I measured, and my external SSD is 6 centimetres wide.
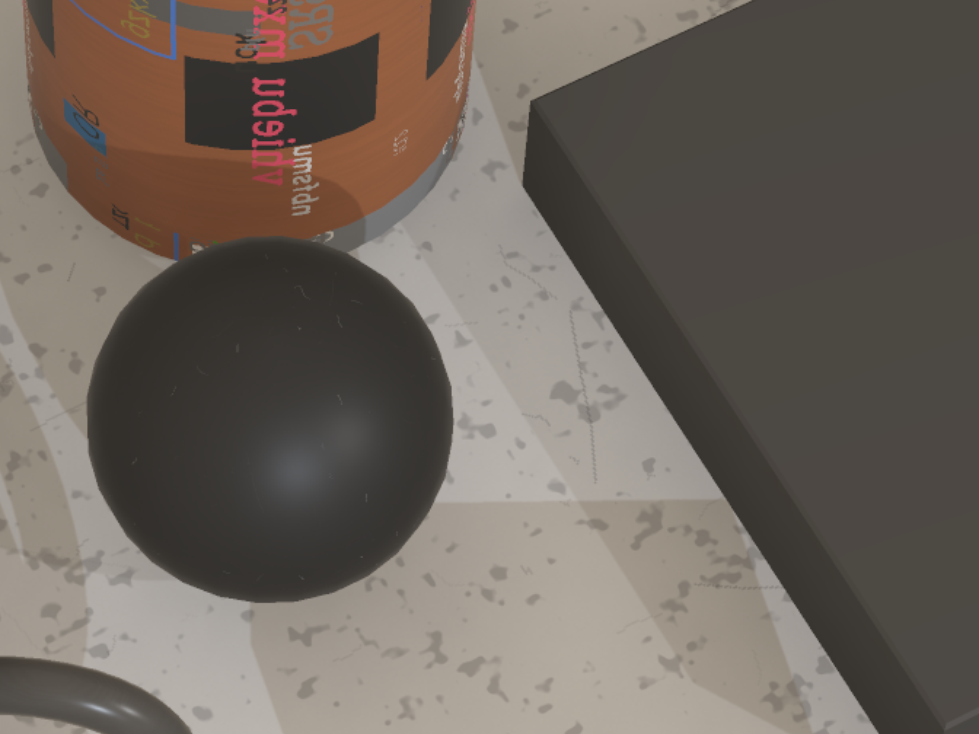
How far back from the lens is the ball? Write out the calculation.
Physical size ≈ 6.5 cm
Opposite edges: (88, 419), (452, 419)
Size in pixels = 452 - 88 = 364 px
Focal length ≈ 5270 px
Depth = focal length * physical size / size in pixels = 5270 * 6.5 / 364 = 94.1 cm
